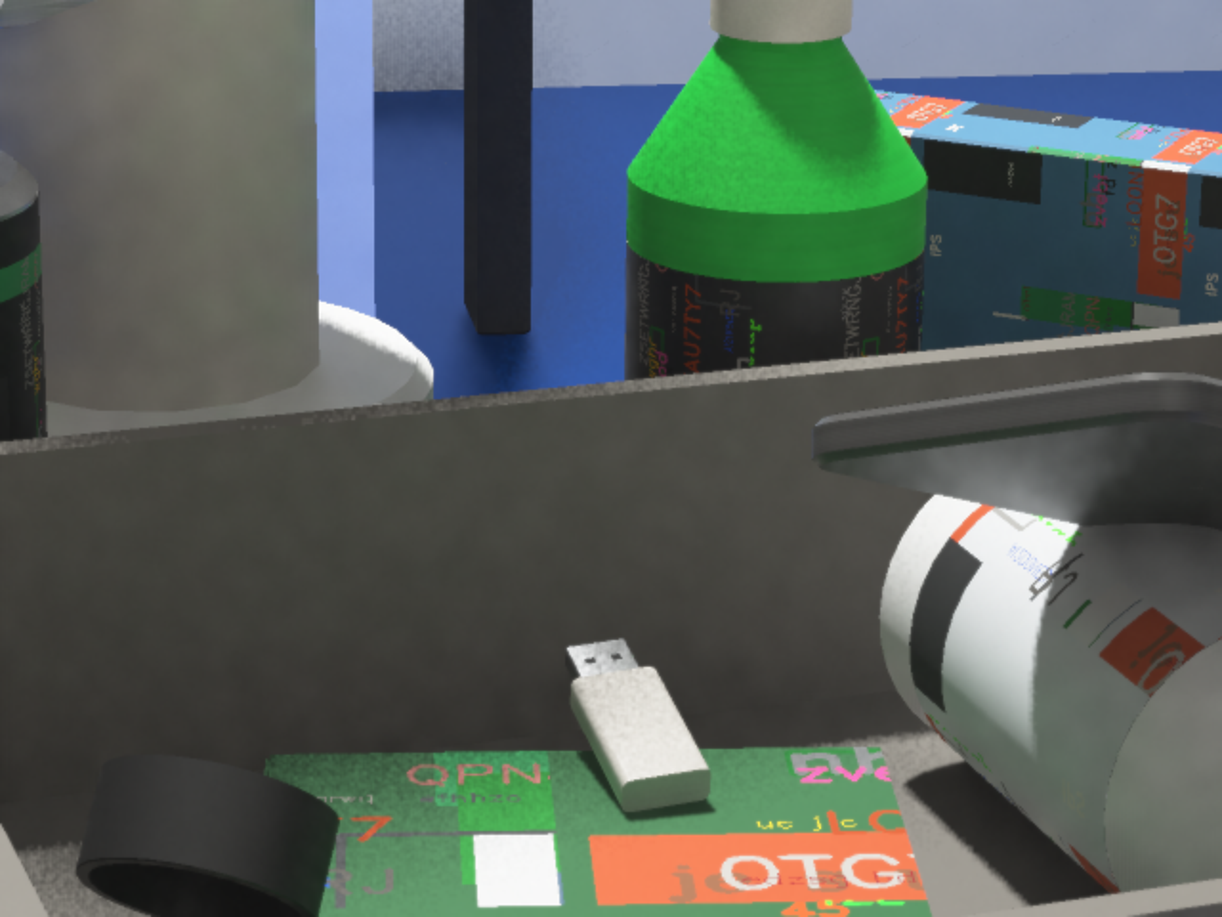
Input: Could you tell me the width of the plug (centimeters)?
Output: roughly 1.8 centimeters
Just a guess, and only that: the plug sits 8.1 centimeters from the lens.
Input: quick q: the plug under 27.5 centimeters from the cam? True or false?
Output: false
